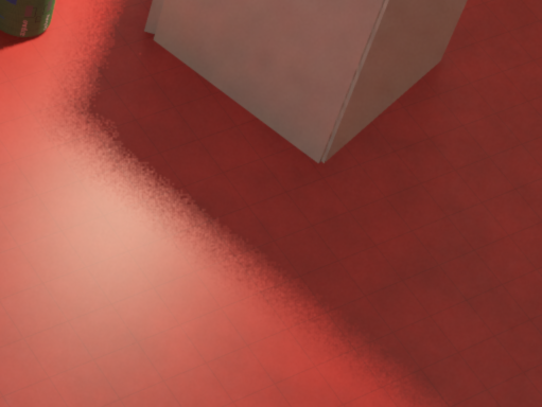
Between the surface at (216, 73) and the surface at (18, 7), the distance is 0.2 m.
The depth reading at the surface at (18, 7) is 2 m.
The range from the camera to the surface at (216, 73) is 2.1 m.
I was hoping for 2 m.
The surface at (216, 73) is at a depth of 2.1 m.
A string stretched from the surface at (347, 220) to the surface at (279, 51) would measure 0.2 m.
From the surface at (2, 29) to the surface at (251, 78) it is 0.3 m.
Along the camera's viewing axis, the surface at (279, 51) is 2 m out.
